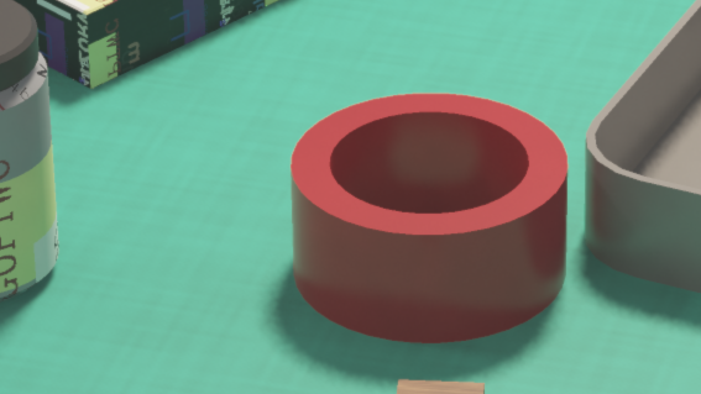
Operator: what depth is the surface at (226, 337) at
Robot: Approximately 1.52 m.
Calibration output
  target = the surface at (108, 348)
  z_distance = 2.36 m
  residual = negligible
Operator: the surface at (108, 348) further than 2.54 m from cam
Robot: no
